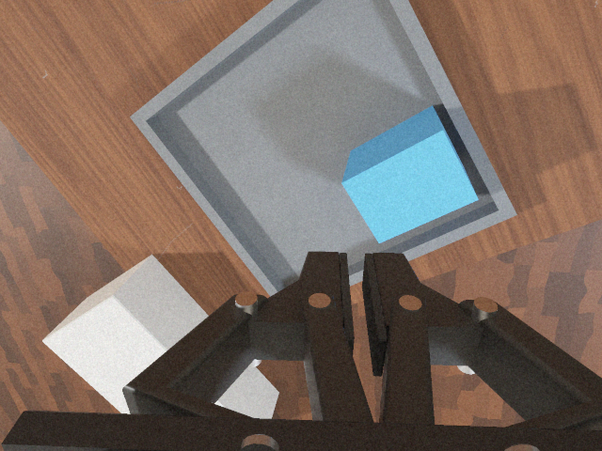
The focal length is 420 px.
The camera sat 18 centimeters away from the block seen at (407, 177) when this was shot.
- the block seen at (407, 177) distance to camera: 18 centimeters
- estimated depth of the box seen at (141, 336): 26.2 centimeters
